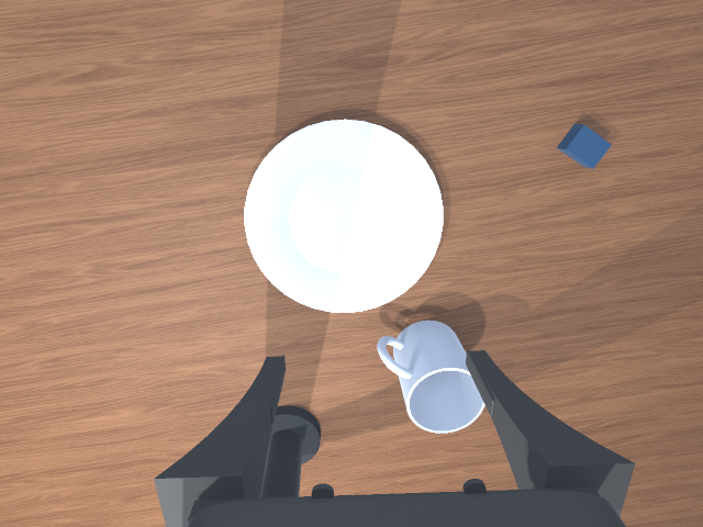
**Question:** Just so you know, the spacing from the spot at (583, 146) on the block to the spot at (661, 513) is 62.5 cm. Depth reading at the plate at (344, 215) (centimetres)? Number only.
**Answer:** 44.7

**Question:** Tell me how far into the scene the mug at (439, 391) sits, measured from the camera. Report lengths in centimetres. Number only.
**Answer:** 49.9

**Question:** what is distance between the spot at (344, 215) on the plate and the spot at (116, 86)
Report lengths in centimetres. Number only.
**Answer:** 25.6

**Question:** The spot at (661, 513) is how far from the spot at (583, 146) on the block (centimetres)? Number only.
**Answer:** 62.5

